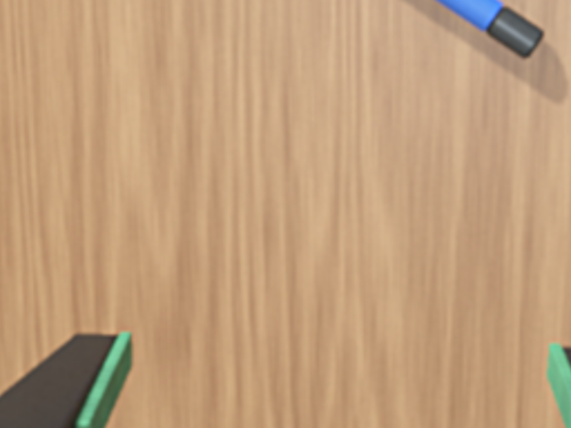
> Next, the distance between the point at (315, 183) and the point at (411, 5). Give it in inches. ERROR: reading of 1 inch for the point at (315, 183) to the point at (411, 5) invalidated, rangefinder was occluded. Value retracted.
2.1 inches
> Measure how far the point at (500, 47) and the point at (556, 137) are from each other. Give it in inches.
1 inch
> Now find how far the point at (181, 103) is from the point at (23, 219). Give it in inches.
2.3 inches
